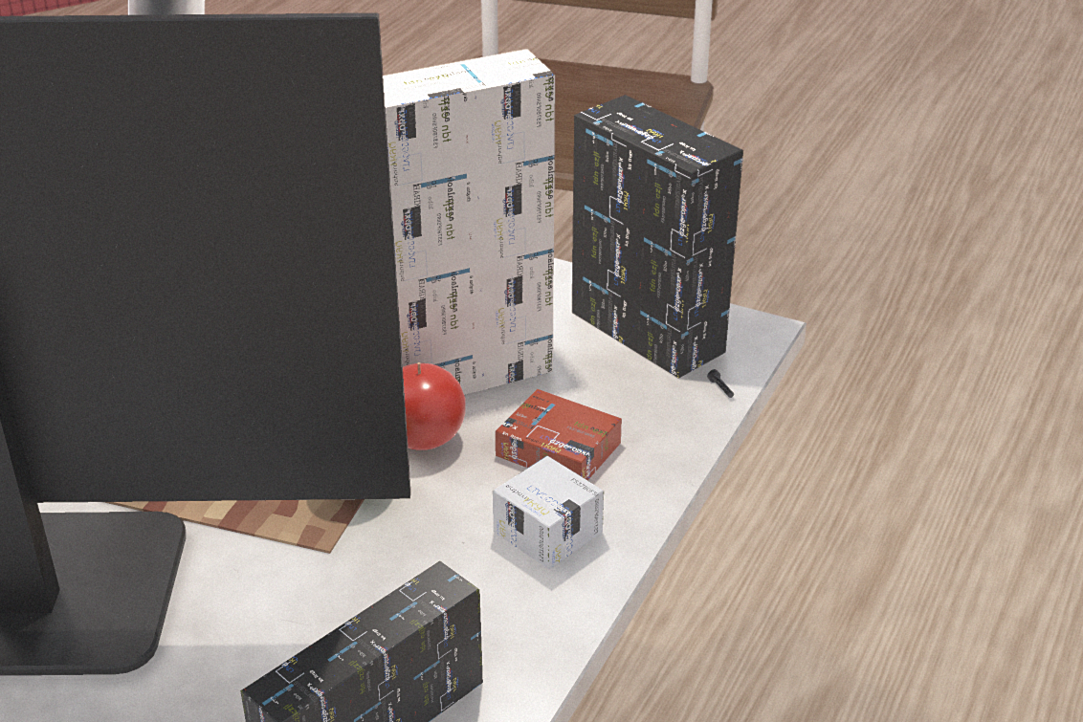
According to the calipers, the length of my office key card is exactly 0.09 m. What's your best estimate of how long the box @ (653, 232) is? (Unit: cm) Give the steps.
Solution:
Depth: about 135.0 cm
Opposite edges: (639, 354), (660, 111)
Apparent span = sqrt((660 - 639)^2 + (354 - 111)^2) = 244 px
Focal length: about 1500 px
Actual span = depth * apparent span / focal length = 135.0 * 244 / 1500 = 22.0 cm
